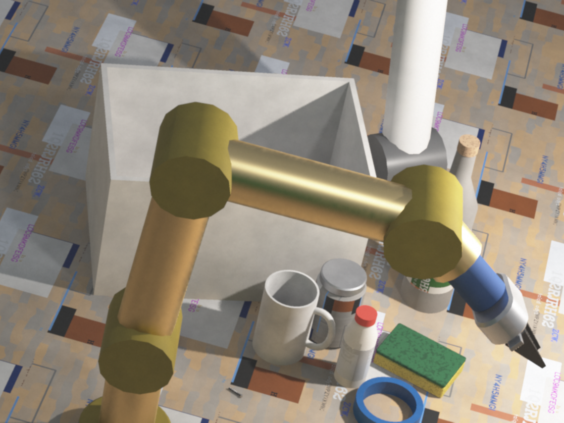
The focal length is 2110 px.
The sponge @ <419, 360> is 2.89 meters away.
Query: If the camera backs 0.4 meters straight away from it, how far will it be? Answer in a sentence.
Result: It works out to 3.29 meters.
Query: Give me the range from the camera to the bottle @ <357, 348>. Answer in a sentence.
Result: The camera is 2.82 meters from the bottle @ <357, 348>.
